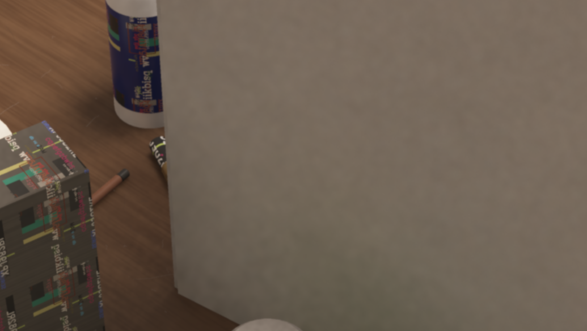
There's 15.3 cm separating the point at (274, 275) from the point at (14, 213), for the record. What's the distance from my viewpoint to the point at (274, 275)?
99.5 cm from the camera.
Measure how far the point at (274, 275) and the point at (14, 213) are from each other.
15.3 cm, as you mentioned.
